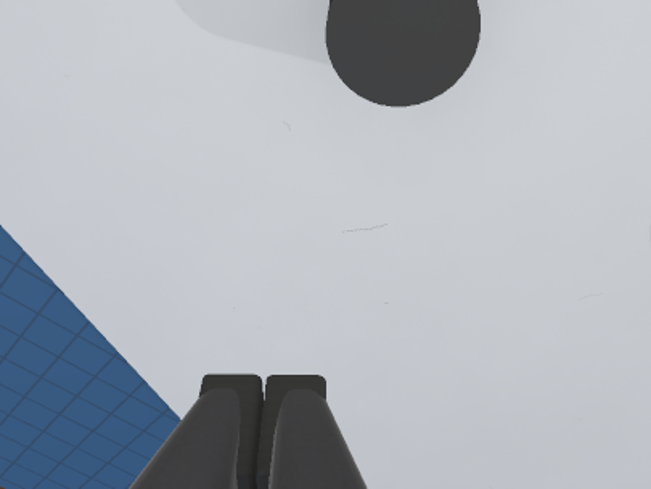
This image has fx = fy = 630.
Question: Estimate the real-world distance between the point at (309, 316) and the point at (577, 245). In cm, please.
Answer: 10.2 cm

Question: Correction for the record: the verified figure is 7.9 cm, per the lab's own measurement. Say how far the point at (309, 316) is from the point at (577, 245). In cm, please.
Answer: 7.9 cm

